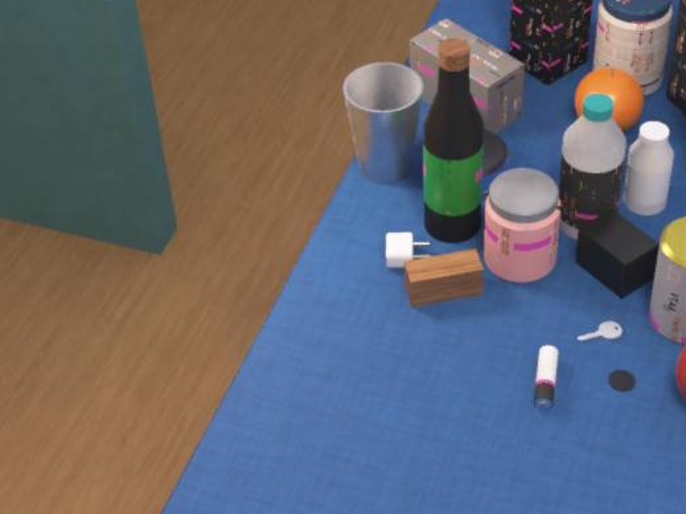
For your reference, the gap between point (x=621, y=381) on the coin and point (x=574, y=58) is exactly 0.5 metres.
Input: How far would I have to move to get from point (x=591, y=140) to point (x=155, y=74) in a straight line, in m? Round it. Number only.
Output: 2
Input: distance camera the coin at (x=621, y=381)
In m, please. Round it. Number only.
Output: 1.4
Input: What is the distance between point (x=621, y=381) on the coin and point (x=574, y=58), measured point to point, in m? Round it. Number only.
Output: 0.5
